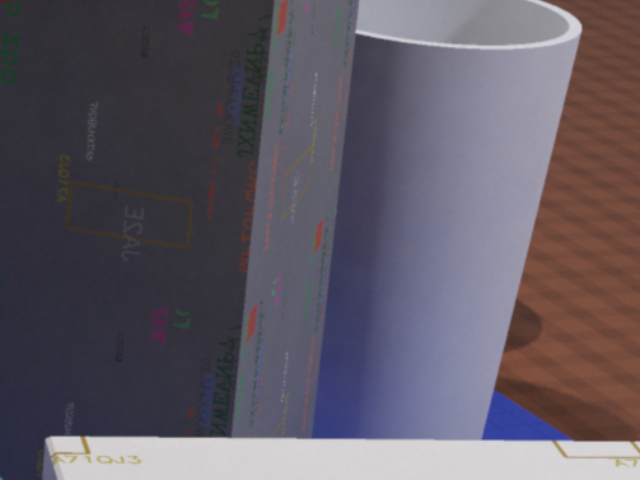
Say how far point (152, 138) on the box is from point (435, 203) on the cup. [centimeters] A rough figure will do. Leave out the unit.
13
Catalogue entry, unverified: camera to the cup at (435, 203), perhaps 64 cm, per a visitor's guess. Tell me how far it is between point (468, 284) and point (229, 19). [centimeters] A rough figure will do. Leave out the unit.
16
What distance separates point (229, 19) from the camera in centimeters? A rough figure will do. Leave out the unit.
49
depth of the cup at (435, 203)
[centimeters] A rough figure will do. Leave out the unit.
62
